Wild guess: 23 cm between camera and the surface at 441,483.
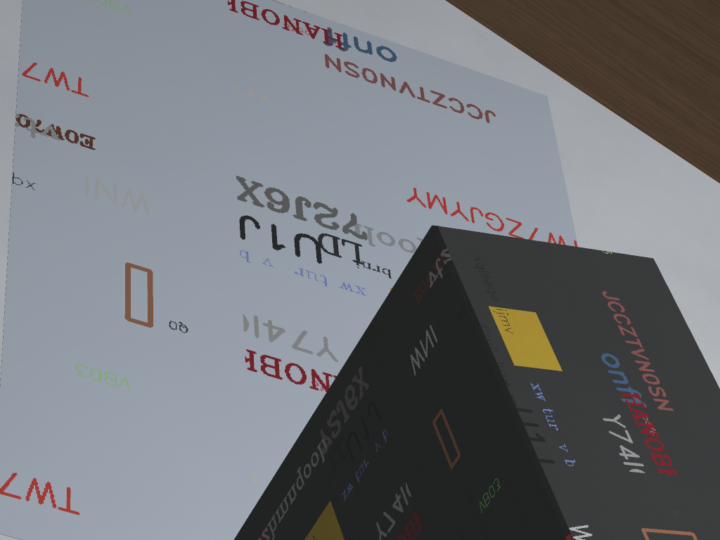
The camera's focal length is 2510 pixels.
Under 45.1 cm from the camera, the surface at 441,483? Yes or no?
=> no
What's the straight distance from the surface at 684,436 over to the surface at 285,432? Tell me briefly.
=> Somewhere around 21.9 cm.
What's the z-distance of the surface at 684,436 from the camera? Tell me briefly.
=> The camera is 54.7 cm from the surface at 684,436.
